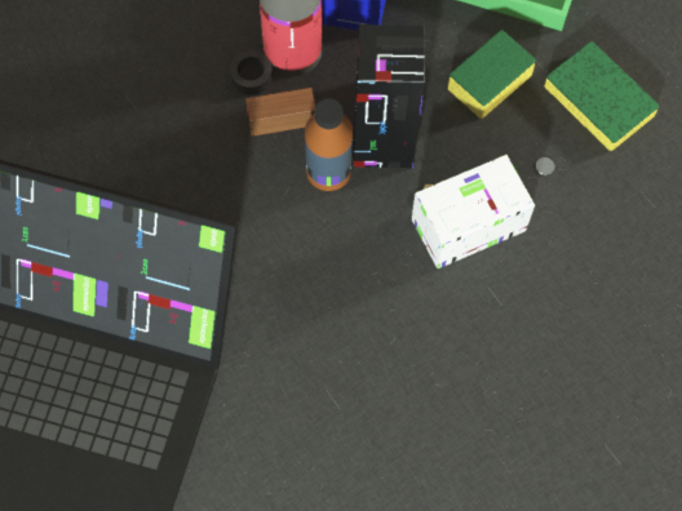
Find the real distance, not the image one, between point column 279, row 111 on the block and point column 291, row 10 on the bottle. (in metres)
Roughly 0.13 meters in a straight line.
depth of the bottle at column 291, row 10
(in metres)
Depth: 1.47 meters.
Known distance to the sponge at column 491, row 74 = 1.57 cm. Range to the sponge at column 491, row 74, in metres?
That 1.57 cm doesn't fit this picture. I'd estimate 1.57 meters.
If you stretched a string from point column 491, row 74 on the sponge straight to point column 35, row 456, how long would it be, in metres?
That's roughly 0.67 meters.
